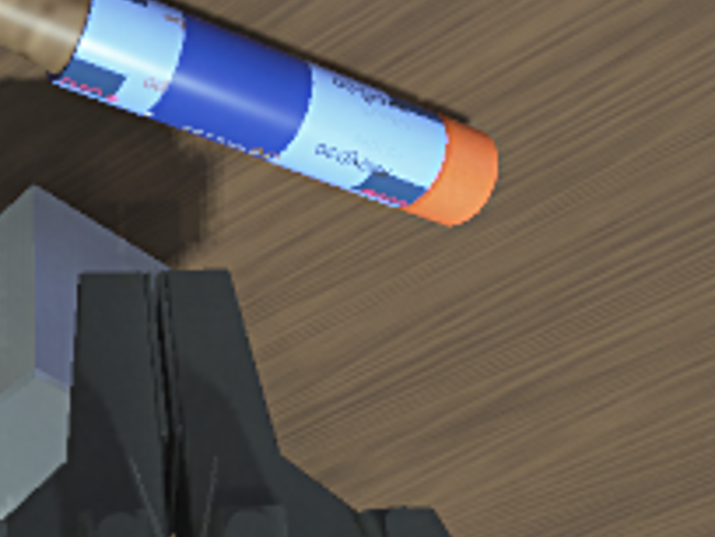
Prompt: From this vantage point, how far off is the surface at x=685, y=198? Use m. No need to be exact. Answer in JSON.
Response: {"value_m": 0.22}

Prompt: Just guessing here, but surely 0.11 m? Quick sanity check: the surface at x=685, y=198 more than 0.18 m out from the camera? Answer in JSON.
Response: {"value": true}

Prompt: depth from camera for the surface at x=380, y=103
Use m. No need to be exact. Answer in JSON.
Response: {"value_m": 0.18}

